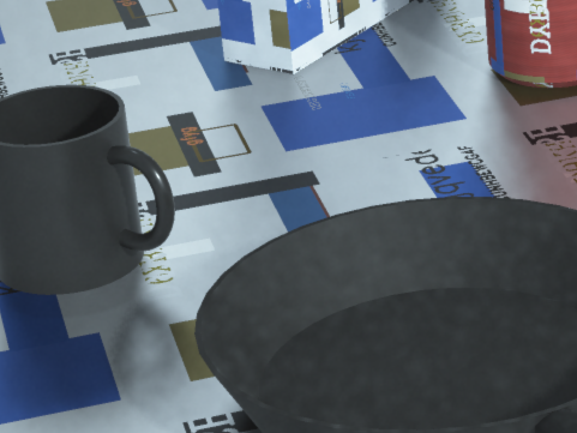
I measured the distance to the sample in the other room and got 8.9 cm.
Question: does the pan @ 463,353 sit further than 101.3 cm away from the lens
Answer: Yes.

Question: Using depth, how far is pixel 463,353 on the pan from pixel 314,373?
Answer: About 7.6 cm apart.

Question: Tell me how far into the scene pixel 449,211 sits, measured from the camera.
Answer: 128.4 cm.

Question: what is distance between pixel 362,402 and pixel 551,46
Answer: Looks like 39.3 cm.

